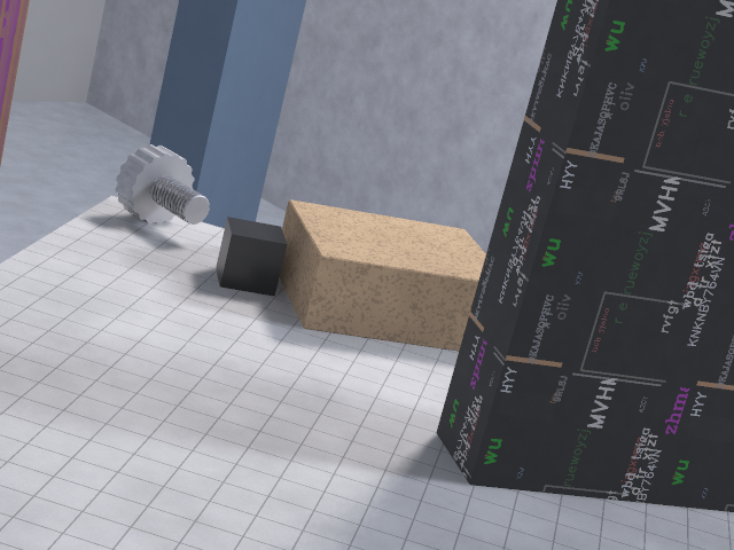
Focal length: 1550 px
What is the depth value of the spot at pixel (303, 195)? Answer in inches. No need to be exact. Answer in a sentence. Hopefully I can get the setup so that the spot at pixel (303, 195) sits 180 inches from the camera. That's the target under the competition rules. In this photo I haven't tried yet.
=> The scene depth at the spot at pixel (303, 195) is 164 inches.
